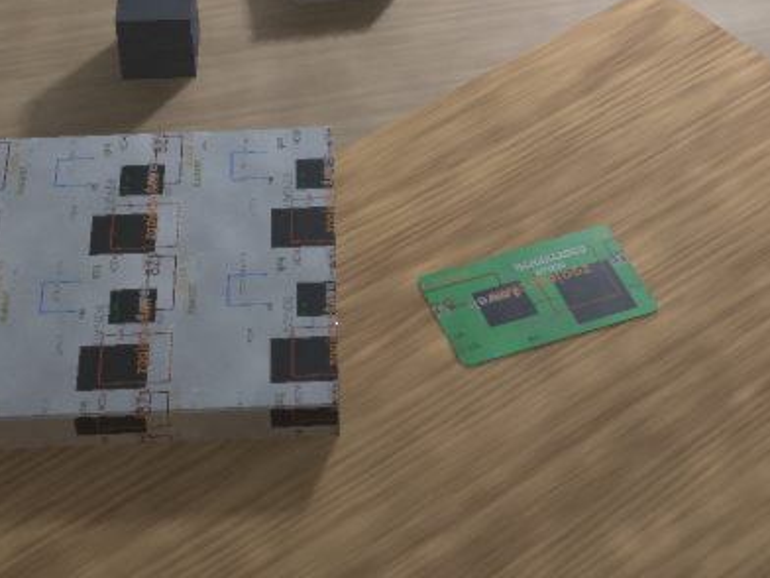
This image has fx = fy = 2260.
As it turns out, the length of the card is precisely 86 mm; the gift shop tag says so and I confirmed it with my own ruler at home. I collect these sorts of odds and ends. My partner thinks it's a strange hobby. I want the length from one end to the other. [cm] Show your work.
Real size = 8.6 cm, as given
No estimate is needed, so the answer is 8.6 cm.
